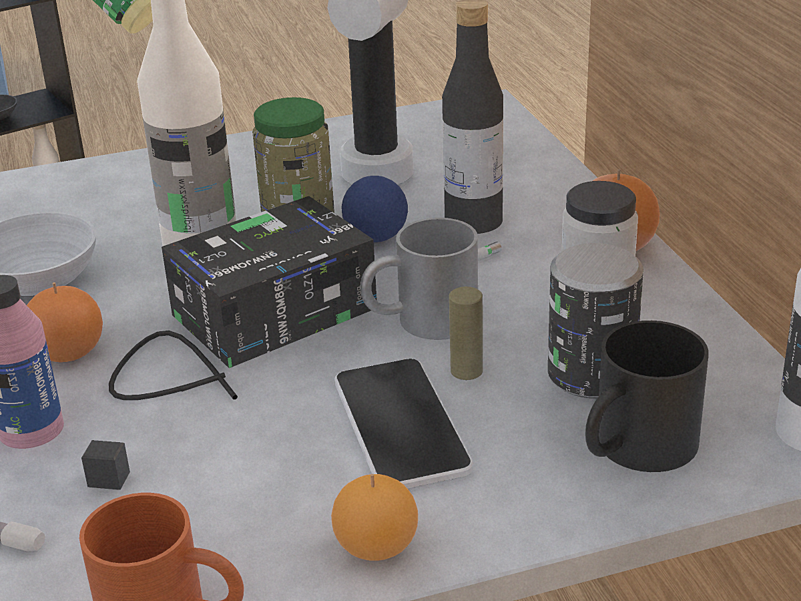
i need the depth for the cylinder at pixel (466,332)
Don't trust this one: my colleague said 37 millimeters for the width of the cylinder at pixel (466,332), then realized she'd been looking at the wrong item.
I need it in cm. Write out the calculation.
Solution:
Actual size: about 2.7 cm
Edges: (450, 333), (482, 333)
Apparent size = 482 - 450 = 32 px
Focal length: about 1290 px
Depth = focal length * actual size / apparent size = 1290 * 2.7 / 32 = 108.8 cm
